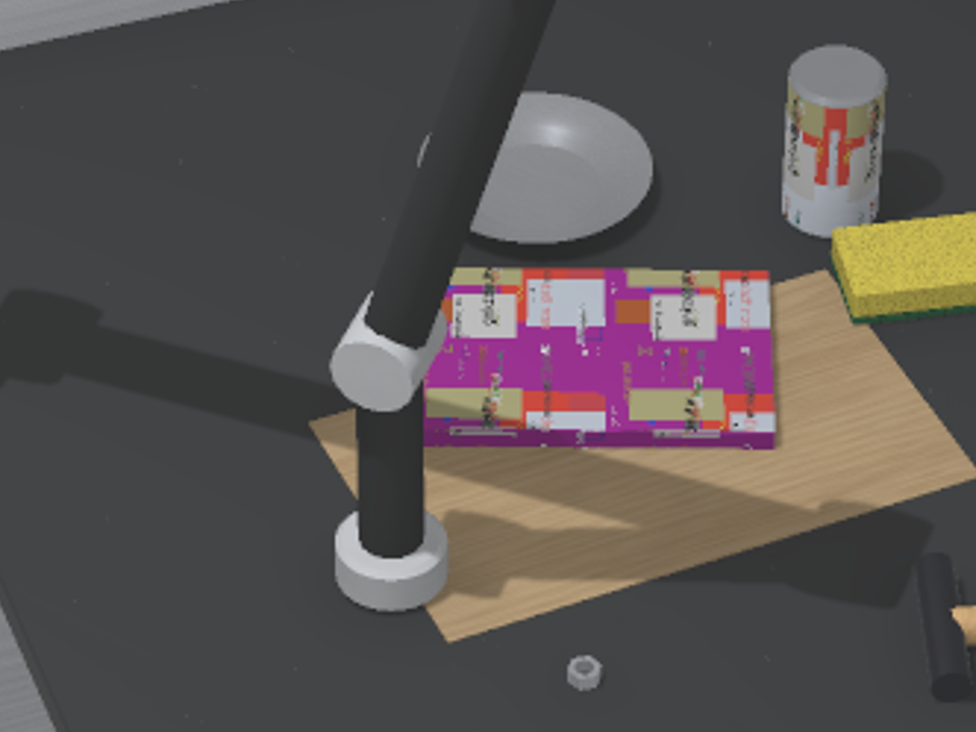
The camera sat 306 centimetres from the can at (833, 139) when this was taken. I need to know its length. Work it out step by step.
Depth: about 306.0 cm (given)
Edge pixels: (827, 237), (839, 49)
Apparent size = sqrt((839 - 827)^2 + (237 - 49)^2) = 188 px
Focal length: about 5520 px
Real size = depth * apparent size / focal length = 306.0 * 188 / 5520 = 10.4 cm
